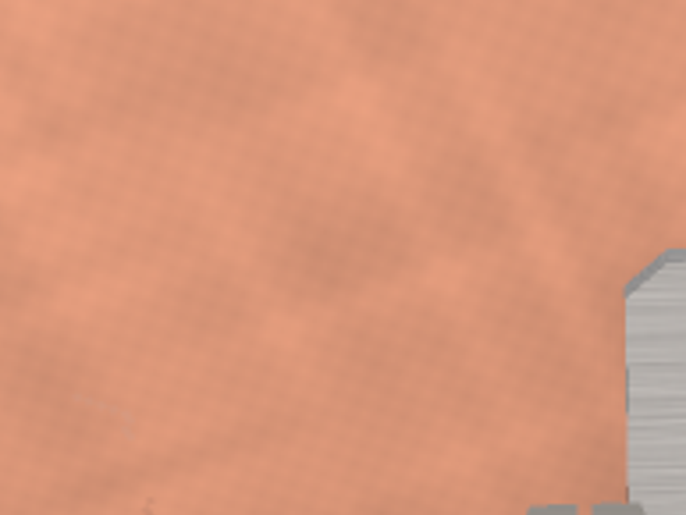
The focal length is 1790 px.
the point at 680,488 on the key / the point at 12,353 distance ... 0.05 metres
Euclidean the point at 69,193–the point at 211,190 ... 0.01 metres
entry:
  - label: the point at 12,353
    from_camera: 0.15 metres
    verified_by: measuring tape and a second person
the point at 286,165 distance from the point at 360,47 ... 0.01 metres
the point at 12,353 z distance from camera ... 0.15 metres
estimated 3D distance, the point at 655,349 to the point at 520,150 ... 0.02 metres
